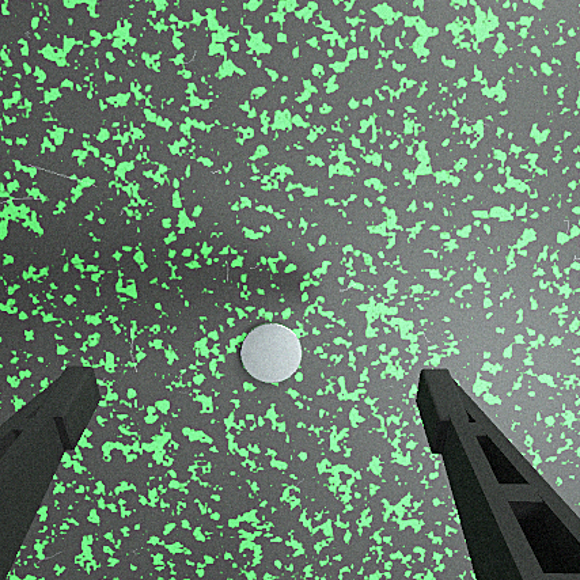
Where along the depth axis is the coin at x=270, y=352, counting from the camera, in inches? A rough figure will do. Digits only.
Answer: 6
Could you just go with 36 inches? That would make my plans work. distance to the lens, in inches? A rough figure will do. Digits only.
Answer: 6
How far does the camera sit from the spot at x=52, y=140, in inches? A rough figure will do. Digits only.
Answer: 6
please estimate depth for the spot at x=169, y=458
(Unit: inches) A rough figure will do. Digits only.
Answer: 6
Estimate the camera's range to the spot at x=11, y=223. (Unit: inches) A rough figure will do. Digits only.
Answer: 6
